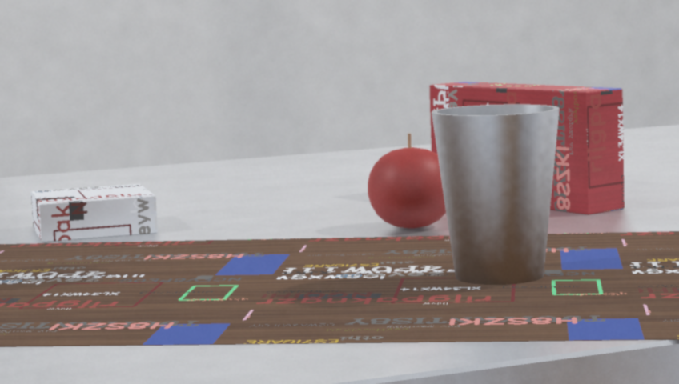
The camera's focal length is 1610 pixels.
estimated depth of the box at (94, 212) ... 1133 mm
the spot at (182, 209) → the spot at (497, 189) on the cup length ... 428 mm
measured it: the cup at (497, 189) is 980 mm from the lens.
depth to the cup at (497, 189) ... 980 mm
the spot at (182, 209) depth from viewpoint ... 1387 mm
